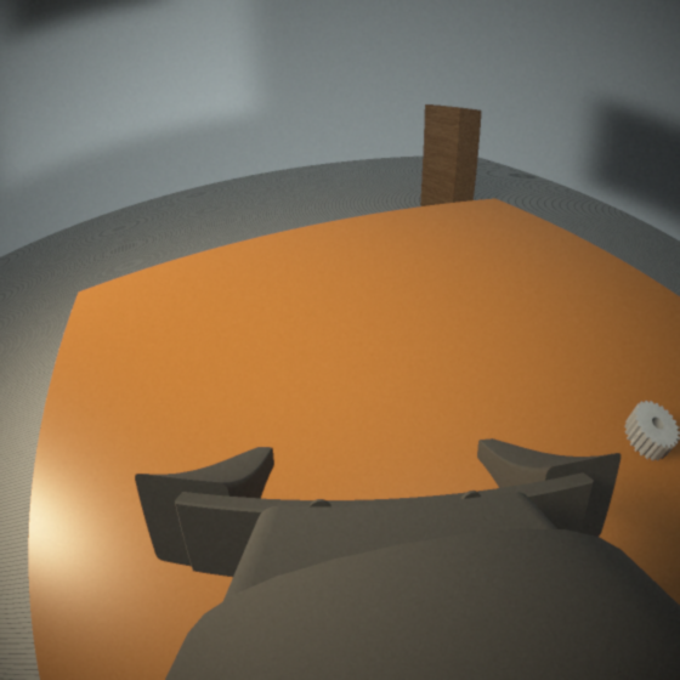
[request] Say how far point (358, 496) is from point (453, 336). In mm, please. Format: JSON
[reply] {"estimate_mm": 154}
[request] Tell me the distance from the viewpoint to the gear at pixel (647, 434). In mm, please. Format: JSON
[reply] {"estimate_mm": 164}
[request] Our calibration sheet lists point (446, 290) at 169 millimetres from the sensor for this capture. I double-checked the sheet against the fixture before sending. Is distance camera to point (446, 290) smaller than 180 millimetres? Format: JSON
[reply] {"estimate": true}
